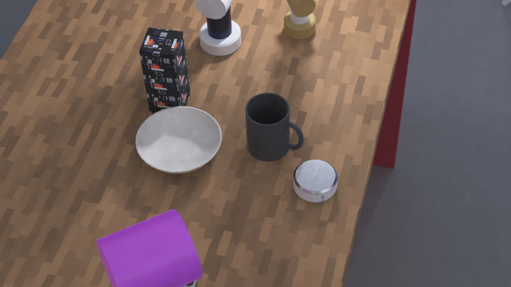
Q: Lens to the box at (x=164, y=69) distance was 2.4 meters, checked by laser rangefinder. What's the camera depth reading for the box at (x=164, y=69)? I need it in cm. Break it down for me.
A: Depth: about 240.0 cm (from the question)
No estimate is needed, so the answer is 240.0 cm.
